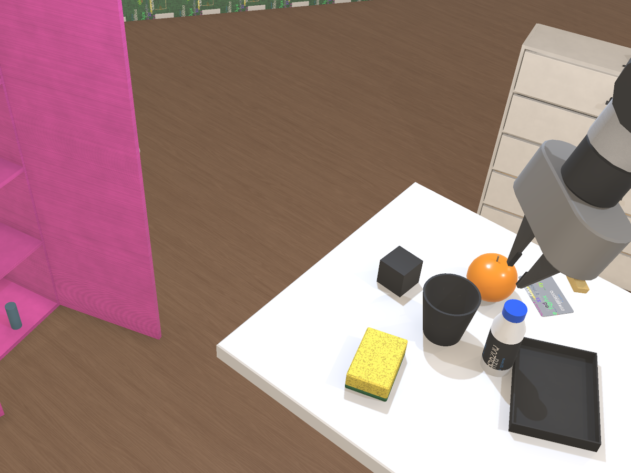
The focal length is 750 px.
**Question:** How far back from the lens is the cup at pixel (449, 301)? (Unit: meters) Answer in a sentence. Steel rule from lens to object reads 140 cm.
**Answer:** That's 1.4 metres.

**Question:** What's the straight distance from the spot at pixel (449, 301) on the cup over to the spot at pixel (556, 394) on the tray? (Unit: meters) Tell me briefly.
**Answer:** Straight line: 0.246 metres.

